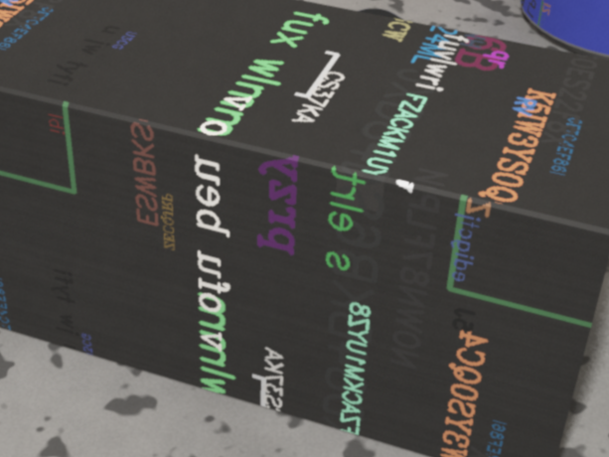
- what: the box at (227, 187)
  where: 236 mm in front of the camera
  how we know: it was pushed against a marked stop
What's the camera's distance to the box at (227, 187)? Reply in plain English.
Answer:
236 mm from the camera.
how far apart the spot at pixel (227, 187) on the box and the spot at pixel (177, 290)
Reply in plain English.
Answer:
I get 35 mm.
